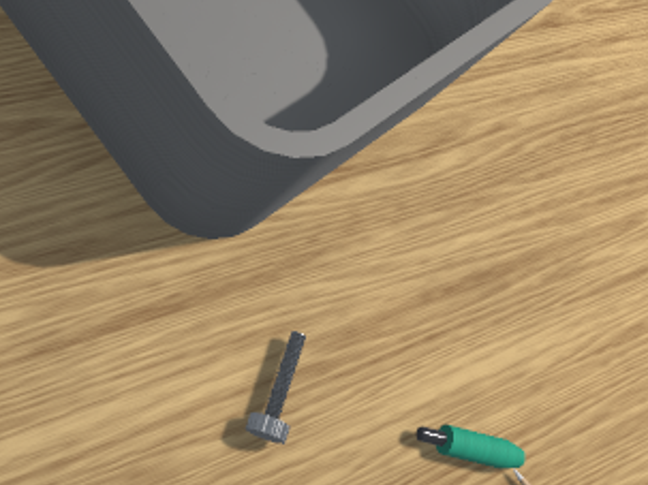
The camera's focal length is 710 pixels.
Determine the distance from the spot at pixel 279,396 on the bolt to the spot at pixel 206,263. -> 5.5 cm.
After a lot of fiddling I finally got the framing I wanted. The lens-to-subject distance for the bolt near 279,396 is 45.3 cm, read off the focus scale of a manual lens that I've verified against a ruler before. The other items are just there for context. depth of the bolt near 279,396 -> 45.3 cm.
